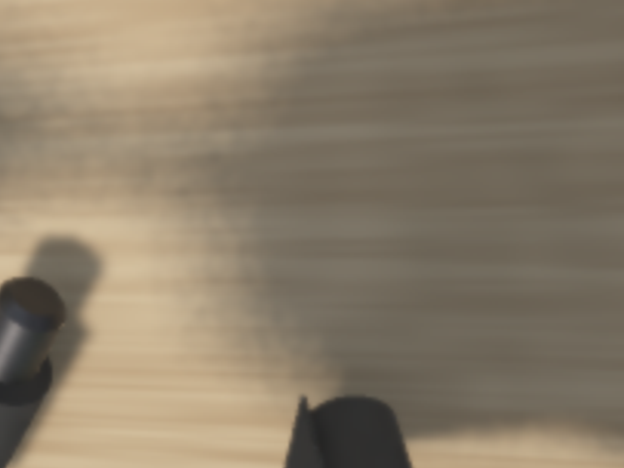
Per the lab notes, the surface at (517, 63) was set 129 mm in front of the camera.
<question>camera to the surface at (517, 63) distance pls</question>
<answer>129 mm.</answer>
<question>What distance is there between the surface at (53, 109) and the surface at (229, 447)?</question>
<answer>61 mm.</answer>
